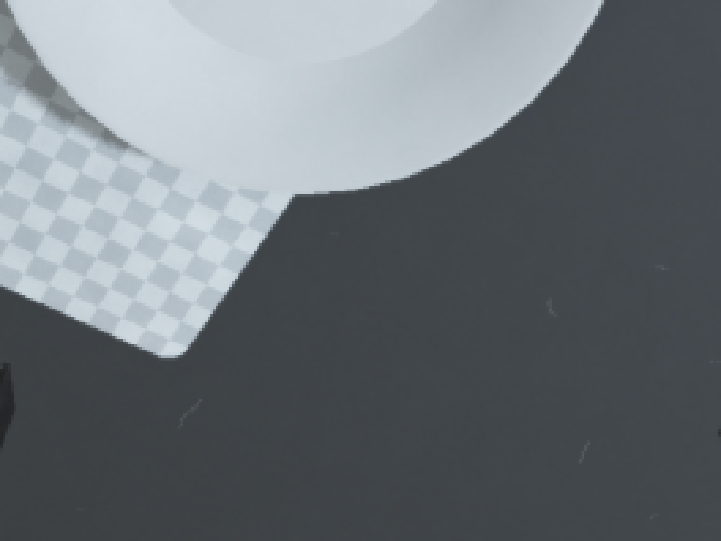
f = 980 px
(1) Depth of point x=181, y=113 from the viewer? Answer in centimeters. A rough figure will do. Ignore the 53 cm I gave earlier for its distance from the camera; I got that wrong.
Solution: 35 cm
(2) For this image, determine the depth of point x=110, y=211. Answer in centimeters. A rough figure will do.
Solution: 39 cm
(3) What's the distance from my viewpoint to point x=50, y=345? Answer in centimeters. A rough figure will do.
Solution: 43 cm
